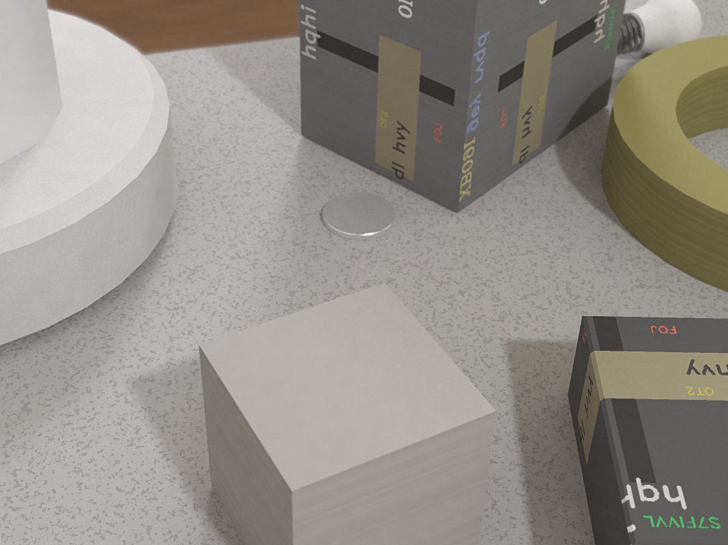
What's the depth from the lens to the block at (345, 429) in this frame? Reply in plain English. Close to 22.2 centimetres.
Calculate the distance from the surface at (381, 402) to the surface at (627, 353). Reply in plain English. The distance is about 6.6 centimetres.
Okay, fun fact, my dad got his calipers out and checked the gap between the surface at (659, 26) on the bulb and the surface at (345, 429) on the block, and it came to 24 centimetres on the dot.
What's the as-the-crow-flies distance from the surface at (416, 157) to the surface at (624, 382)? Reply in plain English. 11.4 centimetres
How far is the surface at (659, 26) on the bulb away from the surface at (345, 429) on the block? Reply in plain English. 24 centimetres, as you mentioned.
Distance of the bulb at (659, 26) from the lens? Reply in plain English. The depth is 40.3 centimetres.
